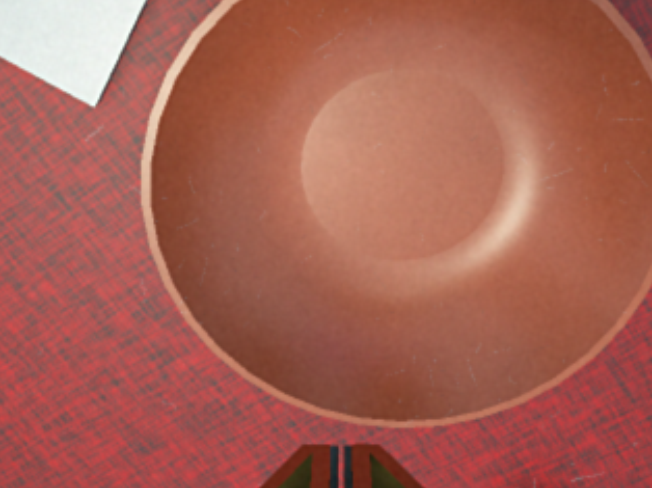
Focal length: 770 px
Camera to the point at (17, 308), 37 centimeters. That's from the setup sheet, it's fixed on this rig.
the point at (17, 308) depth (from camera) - 37 centimeters.
